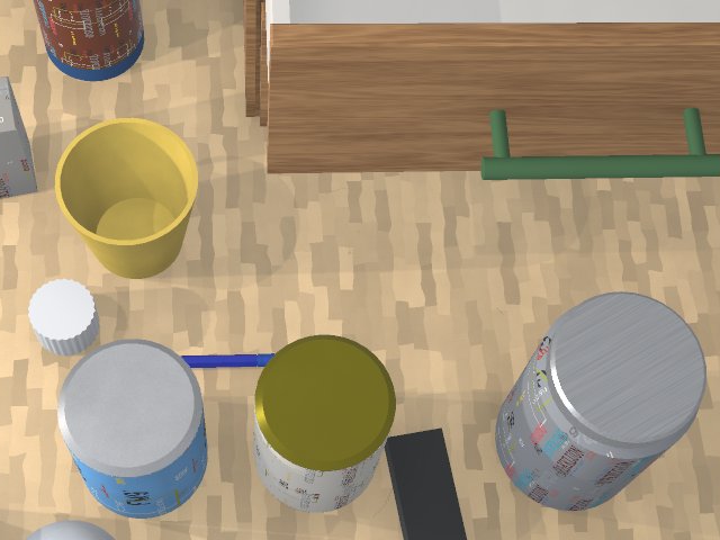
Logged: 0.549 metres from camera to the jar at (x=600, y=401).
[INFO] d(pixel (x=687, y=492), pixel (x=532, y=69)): 0.262 metres
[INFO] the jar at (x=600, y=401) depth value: 0.549 metres
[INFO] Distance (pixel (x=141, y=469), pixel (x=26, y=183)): 0.199 metres
